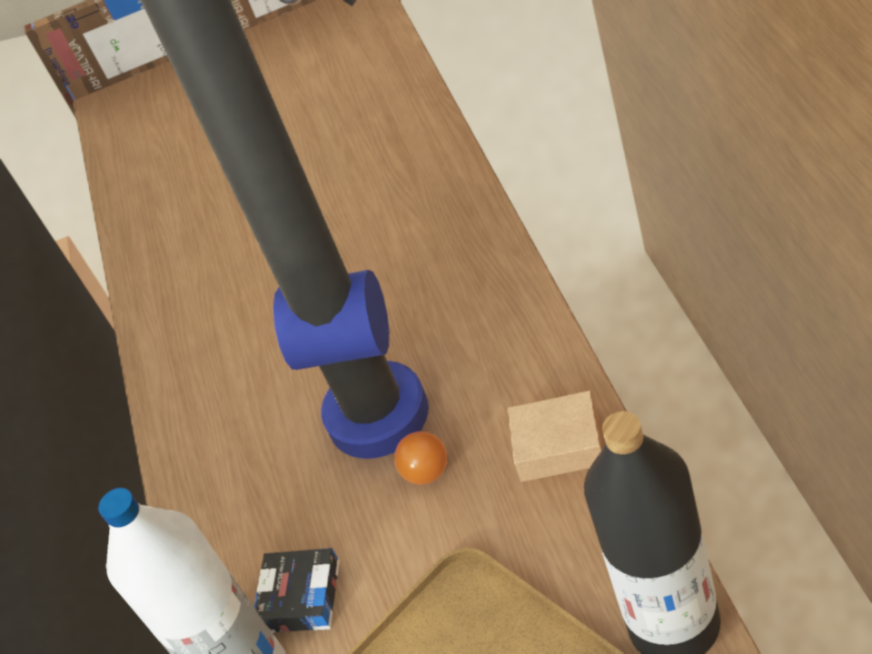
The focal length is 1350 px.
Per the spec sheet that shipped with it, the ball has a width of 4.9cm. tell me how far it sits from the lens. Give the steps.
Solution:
Actual span = 4.9 cm (your figure)
Edges: (394, 457), (446, 457)
Span in the image = 446 − 394 = 52 px
Depth = focal length × actual span / span in the image = 1350 × 4.9 / 52 = 127.2 cm
